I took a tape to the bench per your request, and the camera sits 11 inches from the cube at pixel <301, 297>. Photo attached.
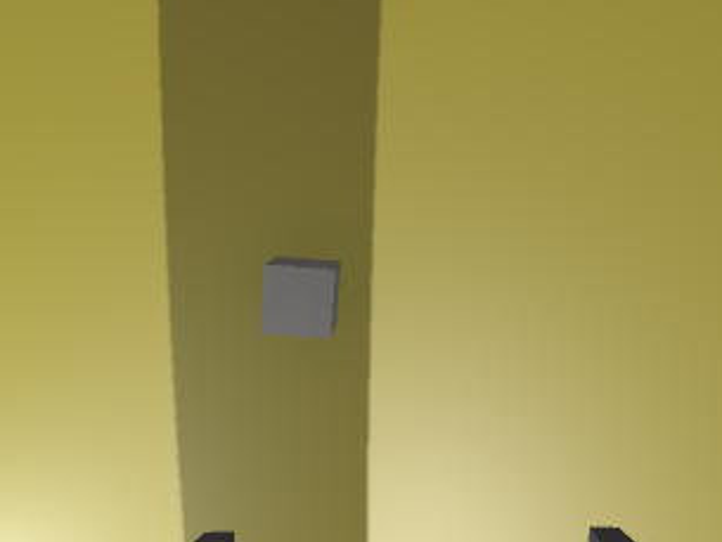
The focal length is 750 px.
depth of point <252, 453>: 12 inches.
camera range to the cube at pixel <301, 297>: 11 inches.
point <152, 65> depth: 12 inches.
